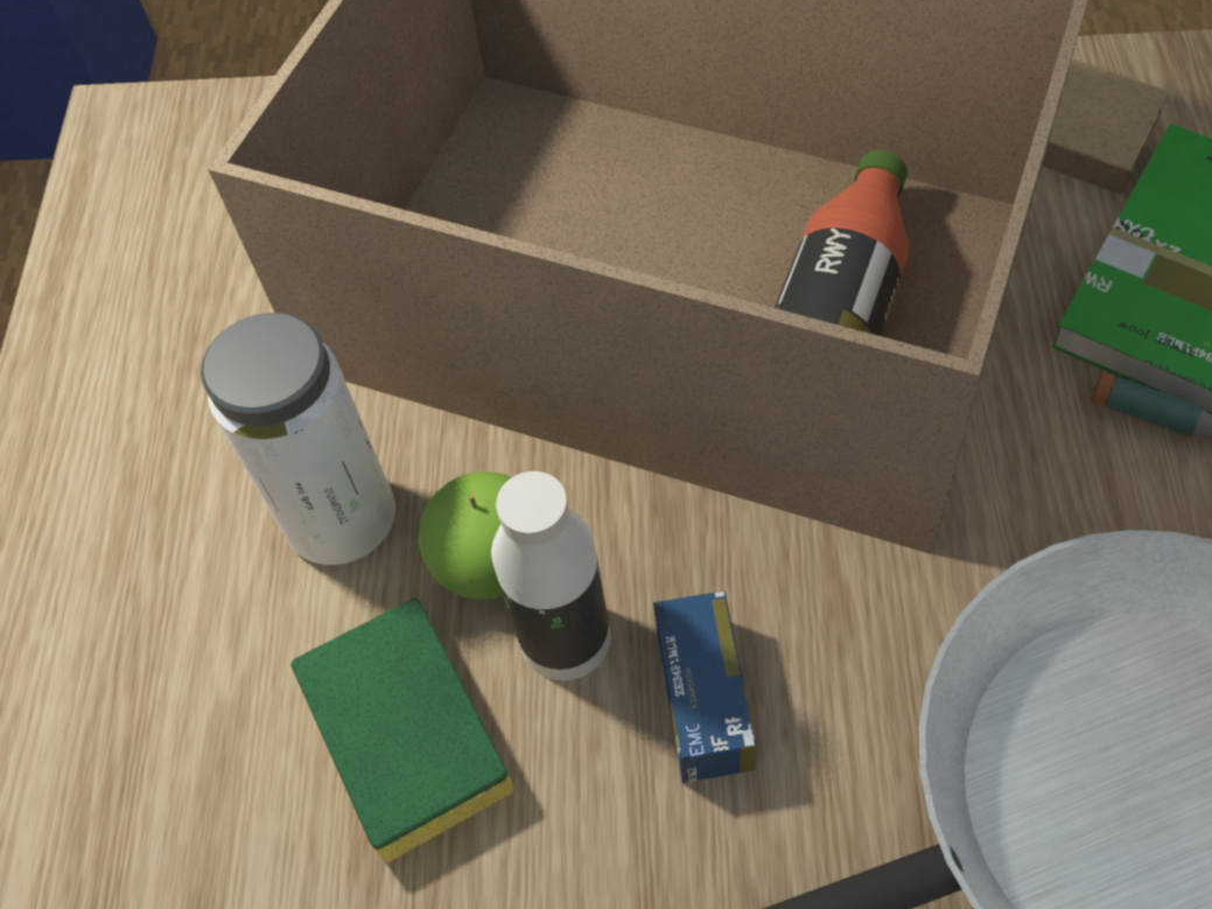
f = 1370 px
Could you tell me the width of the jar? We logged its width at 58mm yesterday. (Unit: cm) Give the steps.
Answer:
Real span ~ 5.8 cm, as given
No estimate is needed, so the answer is 5.8 cm.
